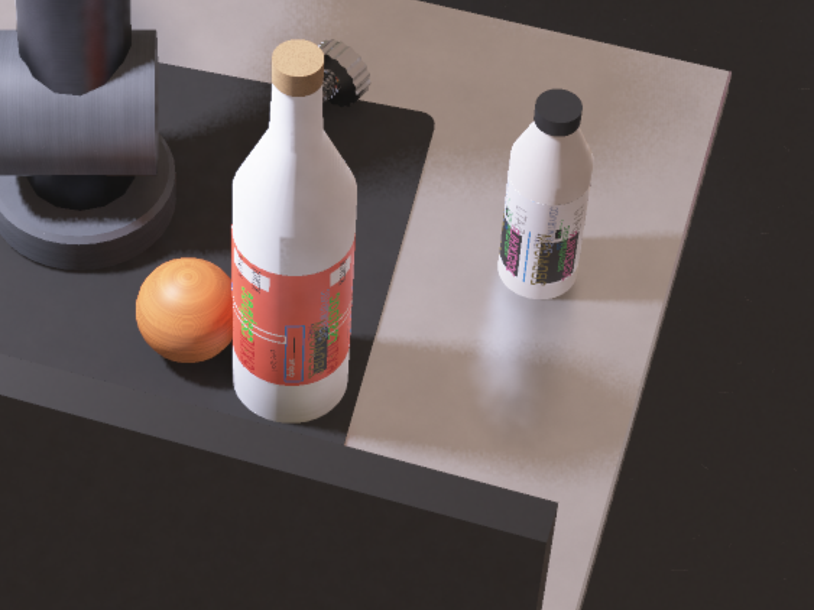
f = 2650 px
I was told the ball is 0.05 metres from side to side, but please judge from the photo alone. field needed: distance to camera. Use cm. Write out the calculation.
True size ≈ 6.2 cm
Endpoints: (136, 310), (232, 310)
Apparent size = 232 - 136 = 96 px
Distance from the camera = focal length · true size / apparent size = 2650 · 6.2 / 96 = 171.1 cm
